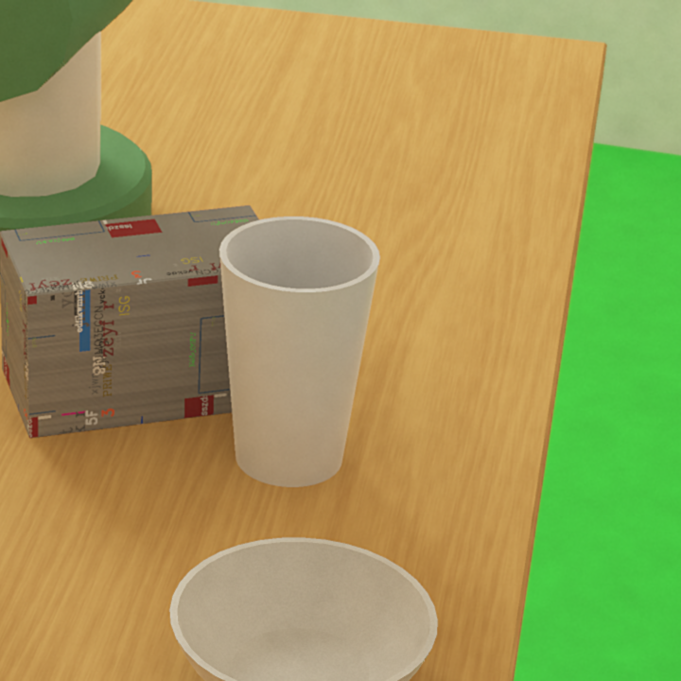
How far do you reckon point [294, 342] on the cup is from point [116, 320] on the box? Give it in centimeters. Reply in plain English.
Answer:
The distance from point [294, 342] on the cup to point [116, 320] on the box is 10.1cm.
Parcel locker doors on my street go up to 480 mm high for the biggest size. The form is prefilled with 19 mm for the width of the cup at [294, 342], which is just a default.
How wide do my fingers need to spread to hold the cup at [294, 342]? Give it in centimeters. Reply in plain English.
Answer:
Measured across, the cup at [294, 342] comes to 6.2cm.
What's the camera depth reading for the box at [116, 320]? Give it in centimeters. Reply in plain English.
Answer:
The camera depth at the box at [116, 320] is 111.7cm.
